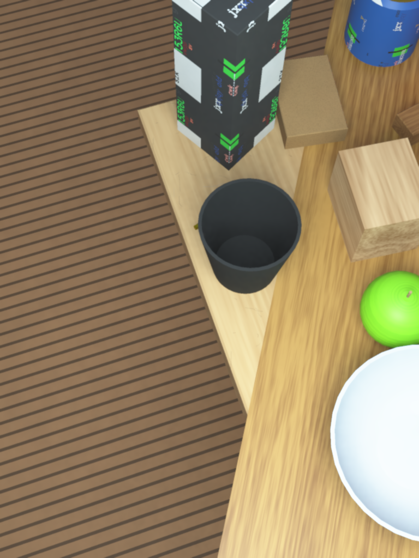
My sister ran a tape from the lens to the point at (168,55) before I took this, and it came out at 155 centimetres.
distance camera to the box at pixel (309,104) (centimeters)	70.4
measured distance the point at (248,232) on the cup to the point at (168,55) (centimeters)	96.3
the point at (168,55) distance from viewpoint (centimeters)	155
